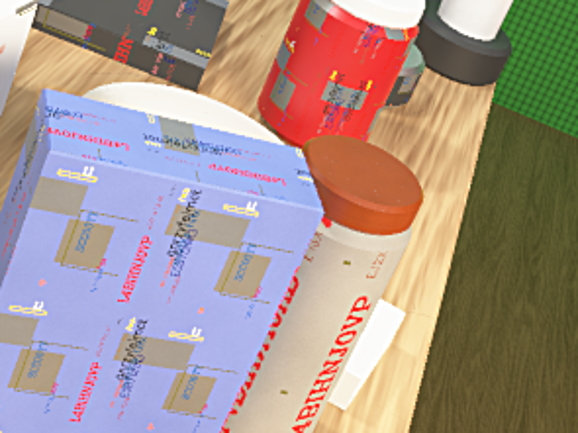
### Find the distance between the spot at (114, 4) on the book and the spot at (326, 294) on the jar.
~41.2 cm

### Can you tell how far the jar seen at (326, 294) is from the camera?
~57 cm

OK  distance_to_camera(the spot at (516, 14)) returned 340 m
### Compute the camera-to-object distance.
I think there's been a mix-up: it looks like 337.3 cm, not 340 m.

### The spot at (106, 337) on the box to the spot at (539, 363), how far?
~213.6 cm

